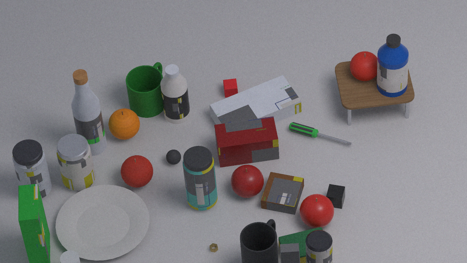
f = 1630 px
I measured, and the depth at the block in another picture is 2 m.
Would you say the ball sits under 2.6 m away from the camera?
No.
